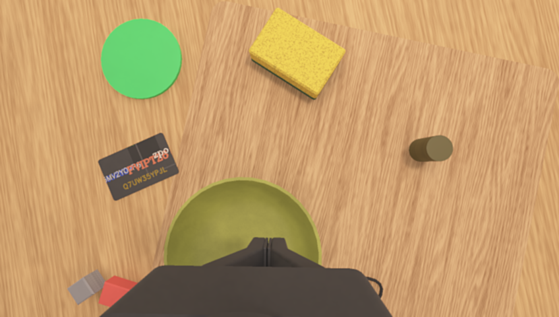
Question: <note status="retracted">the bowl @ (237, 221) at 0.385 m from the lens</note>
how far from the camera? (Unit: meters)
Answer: about 0.277 m

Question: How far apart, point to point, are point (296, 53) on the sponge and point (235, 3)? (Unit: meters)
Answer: about 0.107 m

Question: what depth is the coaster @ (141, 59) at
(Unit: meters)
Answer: about 0.284 m

